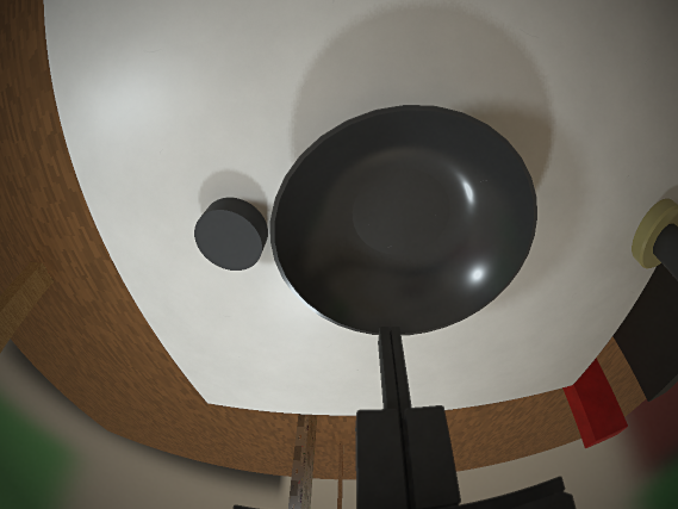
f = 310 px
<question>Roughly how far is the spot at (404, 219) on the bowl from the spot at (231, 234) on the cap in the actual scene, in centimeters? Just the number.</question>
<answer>13.5</answer>
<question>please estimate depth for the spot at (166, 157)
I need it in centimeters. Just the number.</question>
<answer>21.1</answer>
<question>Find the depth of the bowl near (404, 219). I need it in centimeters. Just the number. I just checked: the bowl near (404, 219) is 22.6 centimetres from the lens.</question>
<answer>22.6</answer>
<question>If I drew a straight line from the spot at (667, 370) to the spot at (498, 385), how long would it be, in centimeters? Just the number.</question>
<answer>102.2</answer>
